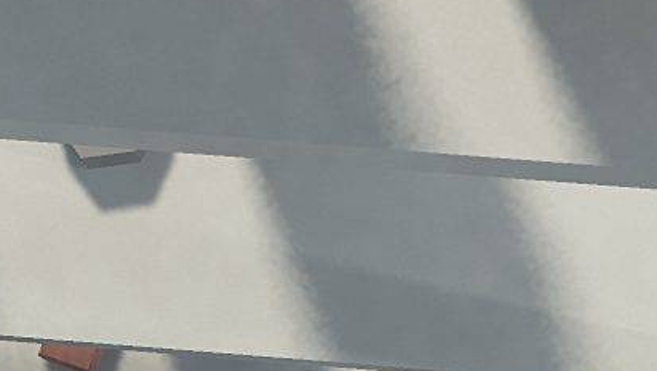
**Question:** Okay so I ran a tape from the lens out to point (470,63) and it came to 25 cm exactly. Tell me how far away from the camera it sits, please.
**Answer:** According to the information above, 25 cm.

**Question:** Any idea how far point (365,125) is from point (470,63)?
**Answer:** I get 1.7 cm.

